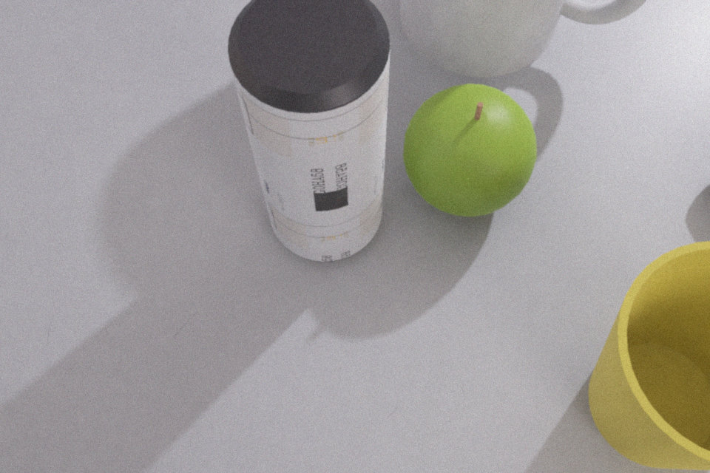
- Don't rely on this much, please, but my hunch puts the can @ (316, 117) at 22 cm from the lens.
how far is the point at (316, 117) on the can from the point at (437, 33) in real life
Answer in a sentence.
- The point at (316, 117) on the can and the point at (437, 33) are 16.1 cm apart.
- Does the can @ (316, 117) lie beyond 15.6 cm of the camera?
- Yes.
